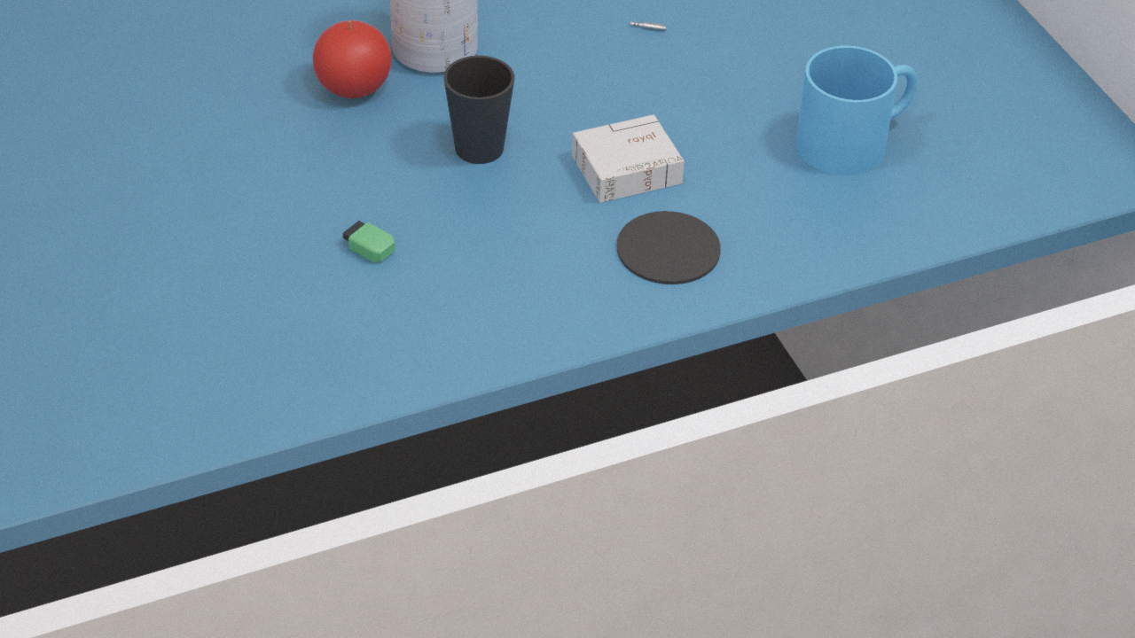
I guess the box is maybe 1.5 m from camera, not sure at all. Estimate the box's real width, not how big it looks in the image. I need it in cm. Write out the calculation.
Depth: about 191.8 cm
Edges: (579, 169), (674, 147)
Size in the image = sqrt((674 - 579)^2 + (169 - 147)^2) = 98 px
Focal length: about 2070 px
Physical size = depth * size in the image / focal length = 191.8 * 98 / 2070 = 9.1 cm
